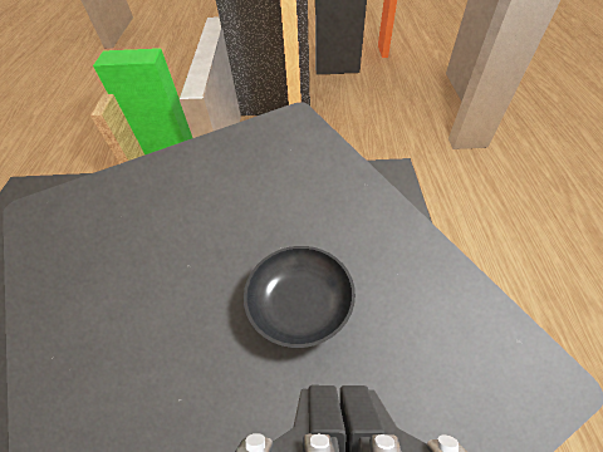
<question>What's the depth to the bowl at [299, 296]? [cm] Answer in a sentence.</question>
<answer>Measured from the camera, the bowl at [299, 296] is 33.3 centimeters away.</answer>
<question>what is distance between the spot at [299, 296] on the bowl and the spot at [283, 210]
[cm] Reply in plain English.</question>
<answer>Straight-line distance, the spot at [299, 296] on the bowl to the spot at [283, 210]: 11.8 centimeters.</answer>
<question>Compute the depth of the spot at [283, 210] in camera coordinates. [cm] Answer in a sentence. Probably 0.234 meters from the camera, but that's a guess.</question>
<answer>The spot at [283, 210] has a depth from the camera of 40.8 centimeters.</answer>
